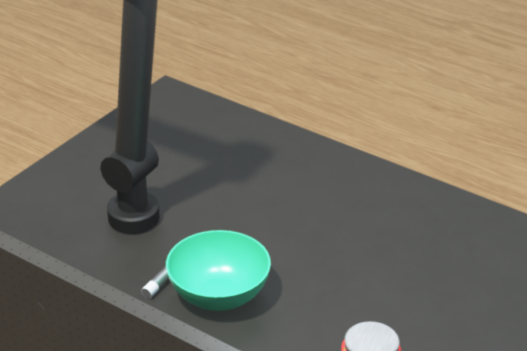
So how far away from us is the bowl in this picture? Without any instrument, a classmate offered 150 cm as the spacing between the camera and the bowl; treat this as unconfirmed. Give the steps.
True size ≈ 16.8 cm
Opposite edges: (167, 270), (269, 270)
Size in the image = 269 − 167 = 102 px
Focal length ≈ 1220 px
Distance from the camera = focal length × true size / size in the image = 1220 × 16.8 / 102 = 200.9 cm
